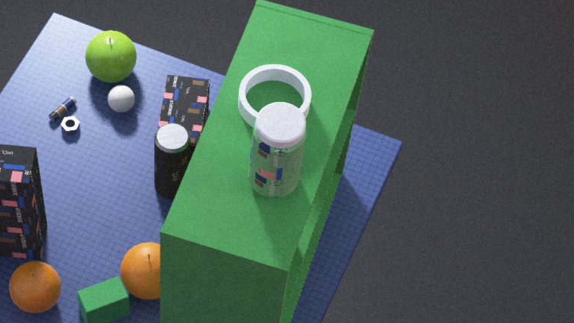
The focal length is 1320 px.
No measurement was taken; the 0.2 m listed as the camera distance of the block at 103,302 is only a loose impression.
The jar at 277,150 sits 1.53 m from the camera.
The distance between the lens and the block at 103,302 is 1.87 m.
